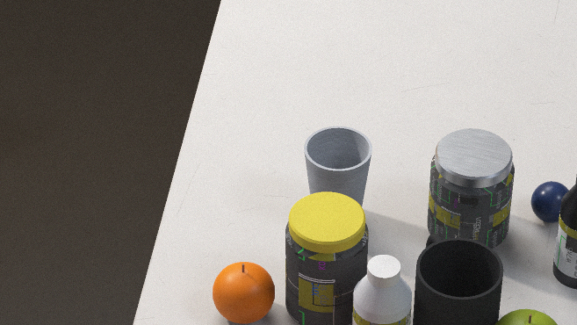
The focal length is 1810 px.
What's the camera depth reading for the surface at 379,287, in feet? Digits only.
5.4

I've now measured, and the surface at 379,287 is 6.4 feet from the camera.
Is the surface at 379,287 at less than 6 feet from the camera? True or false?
false

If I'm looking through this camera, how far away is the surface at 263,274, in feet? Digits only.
6.7

